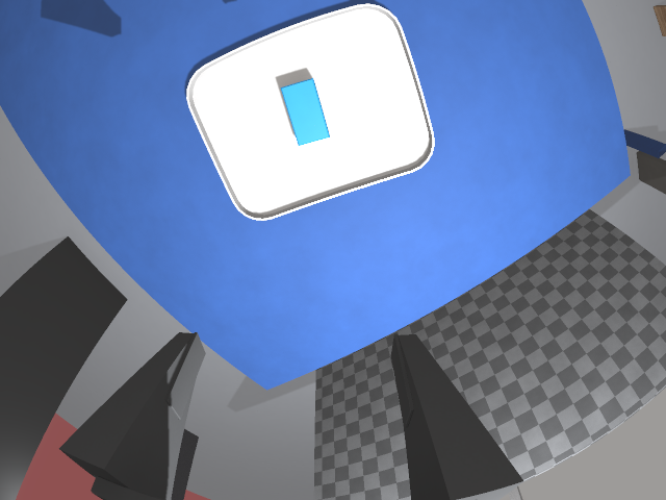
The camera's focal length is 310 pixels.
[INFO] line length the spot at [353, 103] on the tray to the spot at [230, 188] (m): 0.172
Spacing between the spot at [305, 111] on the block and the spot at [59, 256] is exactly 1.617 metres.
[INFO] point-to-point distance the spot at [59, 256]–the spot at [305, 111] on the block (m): 1.617
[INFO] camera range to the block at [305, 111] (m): 0.307
